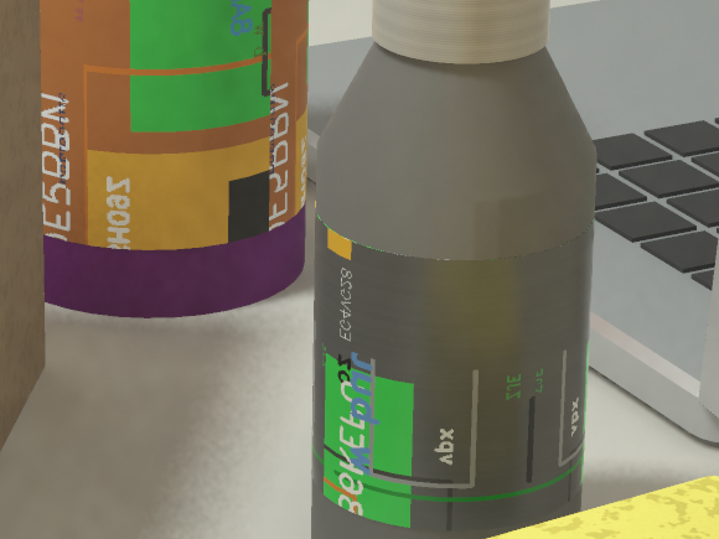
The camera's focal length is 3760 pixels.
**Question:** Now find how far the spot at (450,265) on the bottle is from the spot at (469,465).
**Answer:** 3.7 cm

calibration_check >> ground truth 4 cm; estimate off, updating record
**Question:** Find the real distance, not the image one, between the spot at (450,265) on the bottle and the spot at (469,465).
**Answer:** 4 cm

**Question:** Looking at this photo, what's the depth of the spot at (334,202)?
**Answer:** 68.8 cm

